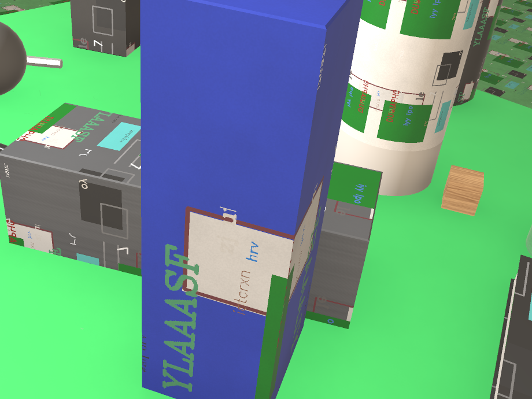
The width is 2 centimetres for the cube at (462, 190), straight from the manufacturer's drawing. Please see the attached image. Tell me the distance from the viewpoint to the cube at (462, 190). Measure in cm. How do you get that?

True span ≈ 2.0 cm (your figure)
Edges: (445, 186), (480, 194)
Span in pixels = √((480 - 445)² + (194 - 186)²) = 36 px
Focal length ≈ 630 px
Distance from the camera = focal length × true span / span in pixels = 630 × 2.0 / 36 = 35.0 cm
